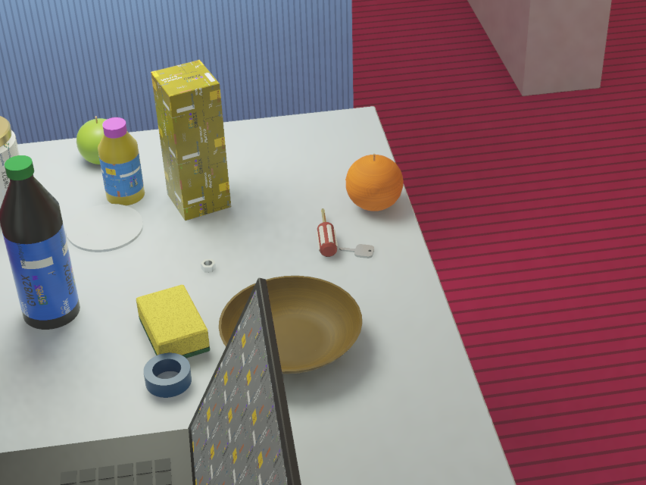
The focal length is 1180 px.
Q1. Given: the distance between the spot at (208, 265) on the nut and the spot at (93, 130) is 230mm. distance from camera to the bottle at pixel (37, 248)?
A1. 1034mm.

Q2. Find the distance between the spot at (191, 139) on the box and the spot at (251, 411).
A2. 408mm.

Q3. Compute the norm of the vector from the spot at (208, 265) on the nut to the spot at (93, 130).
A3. 230mm.

